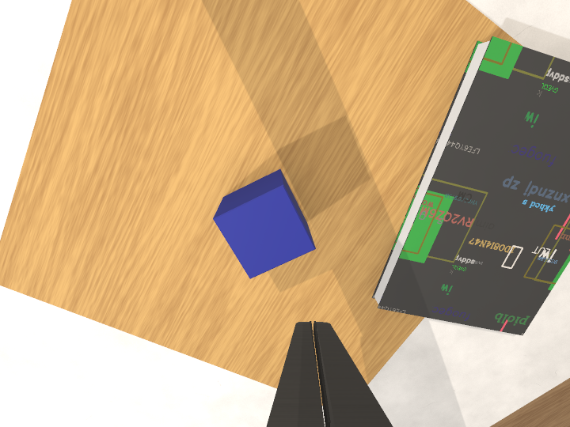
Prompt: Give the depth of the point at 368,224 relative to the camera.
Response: Maybe 282 millimetres.

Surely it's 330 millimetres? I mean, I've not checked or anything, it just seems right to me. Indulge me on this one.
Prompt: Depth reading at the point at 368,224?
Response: Looks like 282 millimetres.

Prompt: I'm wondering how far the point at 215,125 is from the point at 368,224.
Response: About 161 millimetres apart.

